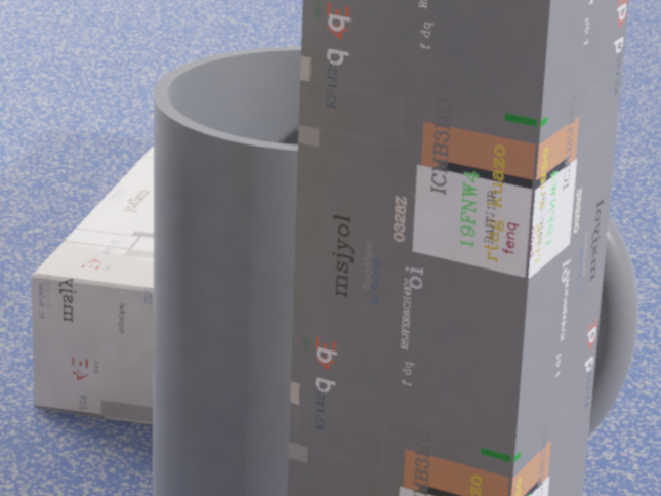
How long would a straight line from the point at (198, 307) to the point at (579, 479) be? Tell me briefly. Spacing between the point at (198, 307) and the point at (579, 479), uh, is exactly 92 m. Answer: Roughly 92 millimetres. The 92 m figure must have the wrong number or unit.
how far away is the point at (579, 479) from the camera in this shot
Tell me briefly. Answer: It's roughly 400 millimetres from the lens.
